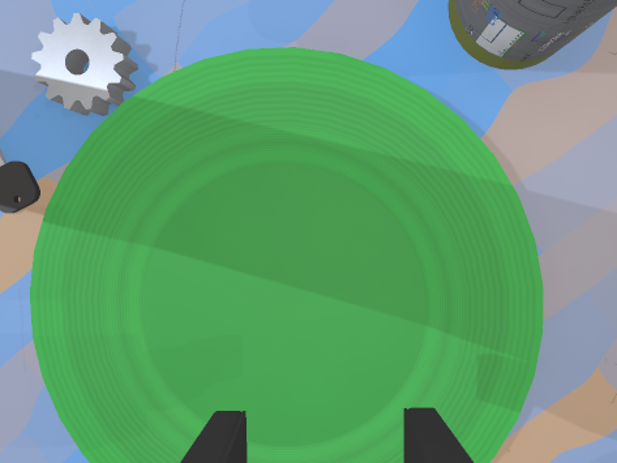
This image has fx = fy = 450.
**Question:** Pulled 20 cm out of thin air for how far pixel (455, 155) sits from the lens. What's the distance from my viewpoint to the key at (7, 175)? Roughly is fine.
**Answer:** 26 cm

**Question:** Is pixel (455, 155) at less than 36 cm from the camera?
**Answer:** yes

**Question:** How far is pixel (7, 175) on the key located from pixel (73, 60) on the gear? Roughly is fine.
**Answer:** 7 cm

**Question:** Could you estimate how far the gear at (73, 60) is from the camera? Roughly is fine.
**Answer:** 24 cm

